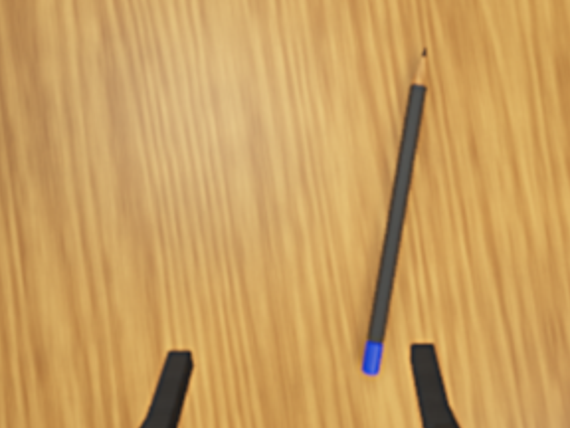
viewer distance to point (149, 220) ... 26.7 cm
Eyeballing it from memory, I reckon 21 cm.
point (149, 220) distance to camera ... 26.7 cm
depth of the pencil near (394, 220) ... 23.9 cm
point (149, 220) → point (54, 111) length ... 6.9 cm
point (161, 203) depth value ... 26.6 cm
